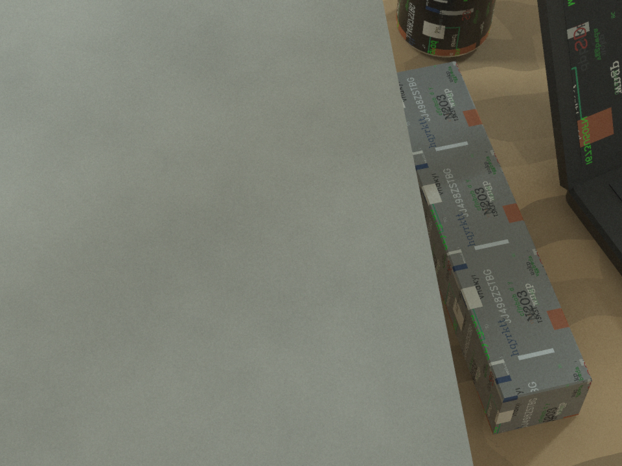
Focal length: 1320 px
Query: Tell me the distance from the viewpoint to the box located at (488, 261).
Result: 613 mm
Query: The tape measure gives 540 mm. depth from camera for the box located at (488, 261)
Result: 540 mm
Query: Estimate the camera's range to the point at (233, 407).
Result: 362 mm
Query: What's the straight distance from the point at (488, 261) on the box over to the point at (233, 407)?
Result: 205 mm
